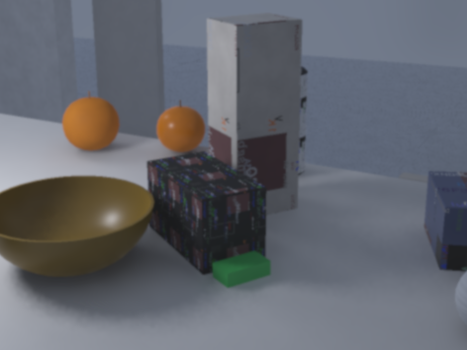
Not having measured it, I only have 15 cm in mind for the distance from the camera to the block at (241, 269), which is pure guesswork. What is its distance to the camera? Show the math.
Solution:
Real size ≈ 5.2 cm
Edges: (213, 277), (269, 260)
Apparent size = sqrt((269 - 213)^2 + (277 - 260)^2) = 59 px
Focal length ≈ 710 px
Distance from the camera = focal length * real size / apparent size = 710 * 5.2 / 59 = 62.6 cm
